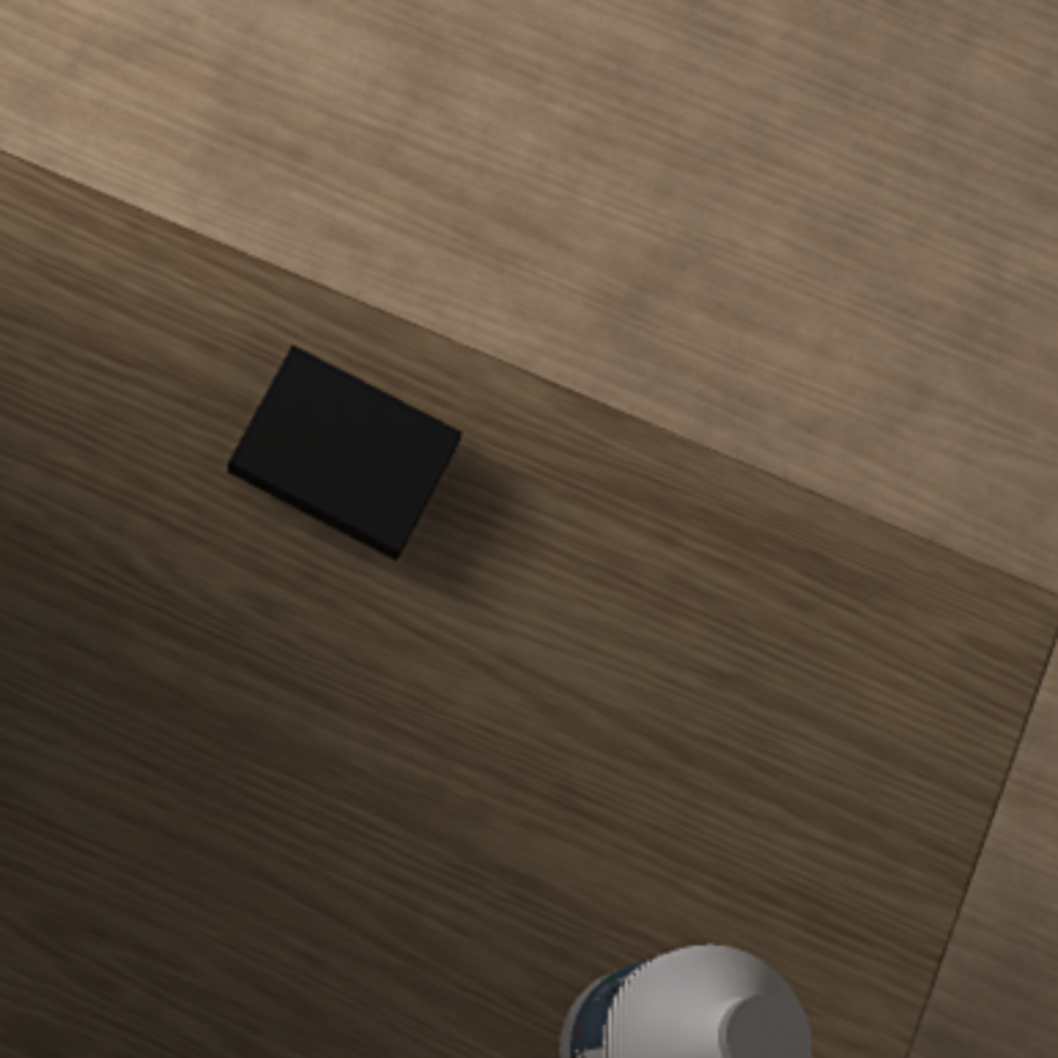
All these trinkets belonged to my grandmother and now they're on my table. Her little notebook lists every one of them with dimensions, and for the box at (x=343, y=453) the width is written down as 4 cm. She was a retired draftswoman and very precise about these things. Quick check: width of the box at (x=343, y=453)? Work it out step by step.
Physical size = 4.0 cm (your figure)
There's nothing to calculate: the width is 4.0 cm.
